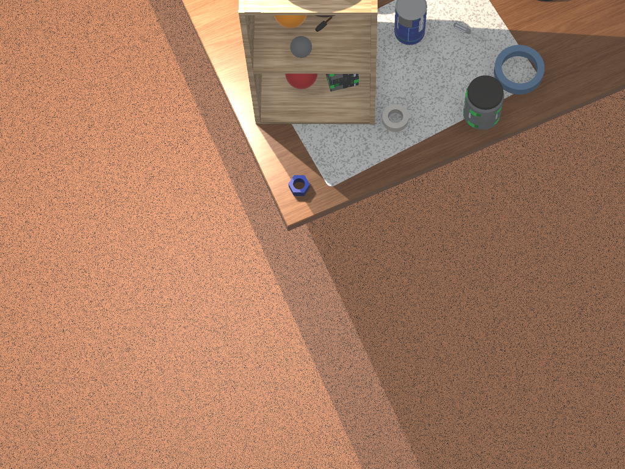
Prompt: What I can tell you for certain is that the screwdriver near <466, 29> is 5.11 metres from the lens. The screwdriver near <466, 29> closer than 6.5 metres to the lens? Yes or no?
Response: Yes.

